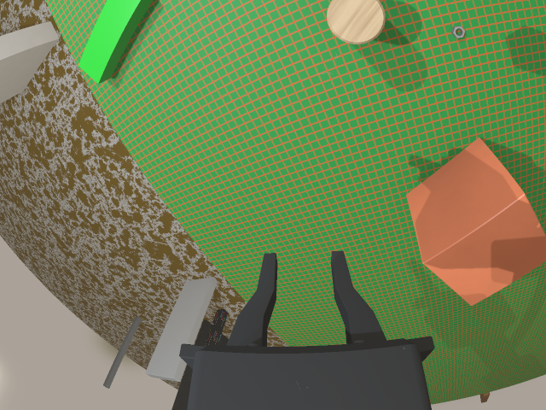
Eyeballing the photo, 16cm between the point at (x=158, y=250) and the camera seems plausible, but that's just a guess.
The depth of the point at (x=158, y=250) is 198cm.
